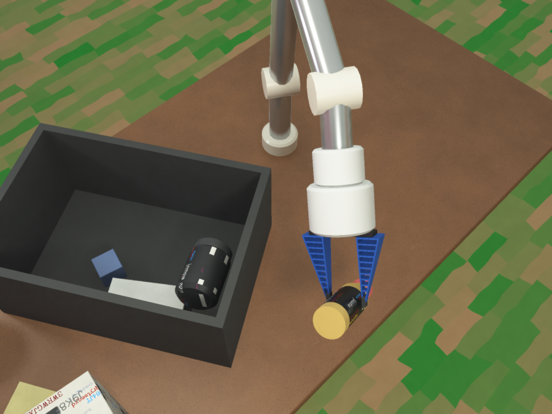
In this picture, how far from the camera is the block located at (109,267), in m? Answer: 0.896m
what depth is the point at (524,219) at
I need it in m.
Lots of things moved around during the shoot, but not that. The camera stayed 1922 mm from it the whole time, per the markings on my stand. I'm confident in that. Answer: 1.922m
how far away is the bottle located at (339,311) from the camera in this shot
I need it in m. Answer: 0.676m
